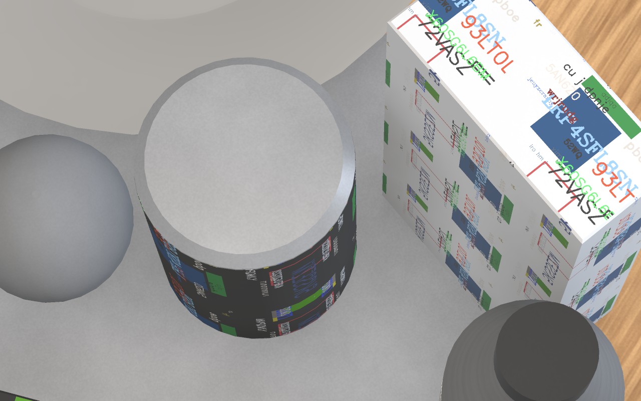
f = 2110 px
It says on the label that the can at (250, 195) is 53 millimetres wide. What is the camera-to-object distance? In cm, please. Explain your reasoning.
Real span ≈ 5.3 cm (as stated)
Opposite edges: (139, 199), (355, 196)
Apparent span = √((355 − 139)² + (199 − 196)²) = 216 px
Depth = focal length × real span ÷ apparent span = 2110 × 5.3 ÷ 216 = 51.8 cm
